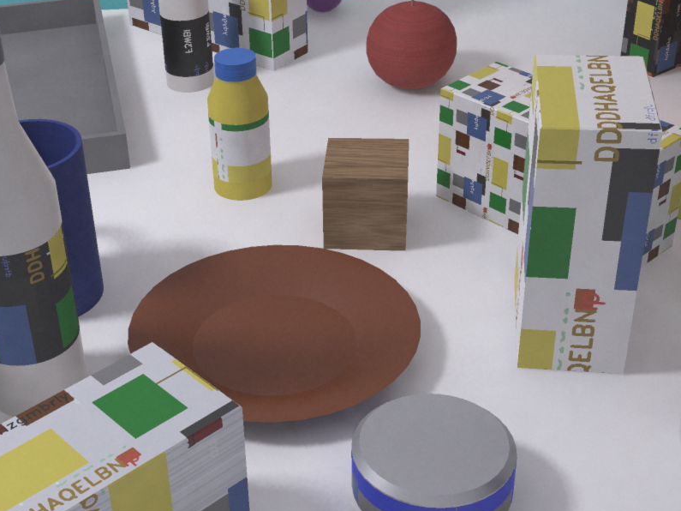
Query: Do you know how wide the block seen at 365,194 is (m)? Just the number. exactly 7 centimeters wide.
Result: 0.07
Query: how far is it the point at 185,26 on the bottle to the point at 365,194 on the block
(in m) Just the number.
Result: 0.363
